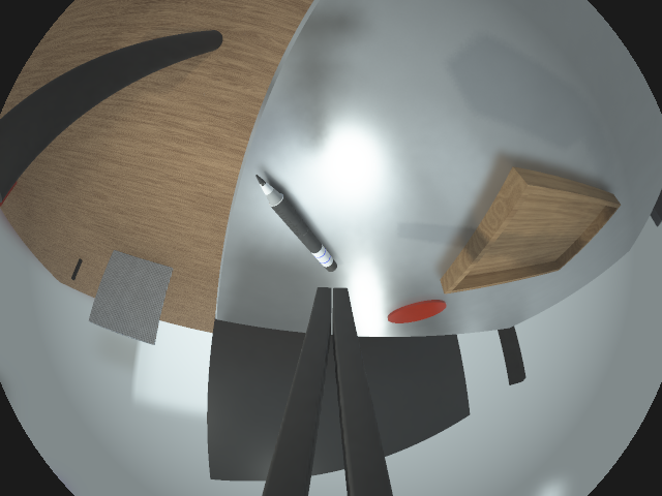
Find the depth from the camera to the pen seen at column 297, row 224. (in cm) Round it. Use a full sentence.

The camera depth at the pen seen at column 297, row 224 is 13 centimetres.

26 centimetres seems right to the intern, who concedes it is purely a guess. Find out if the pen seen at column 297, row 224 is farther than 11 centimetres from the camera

yes

